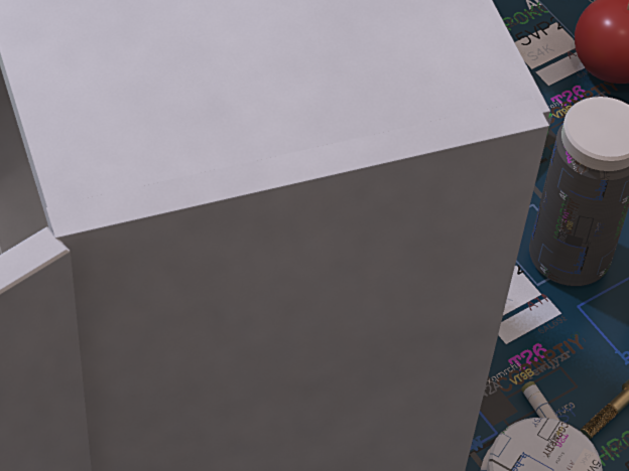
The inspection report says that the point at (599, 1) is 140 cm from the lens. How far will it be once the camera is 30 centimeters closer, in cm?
110 centimeters
